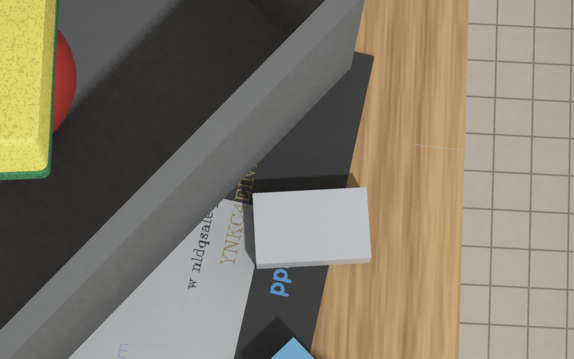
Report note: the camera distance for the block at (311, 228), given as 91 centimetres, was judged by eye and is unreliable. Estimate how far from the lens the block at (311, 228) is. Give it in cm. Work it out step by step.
Actual size ≈ 5.5 cm
Opposite edges: (254, 231), (368, 224)
Size in the image = √((368 - 254)² + (231 - 224)²) = 114 px
Focal length ≈ 1410 px
Depth = focal length × actual size / size in the image = 1410 × 5.5 / 114 = 68.0 cm
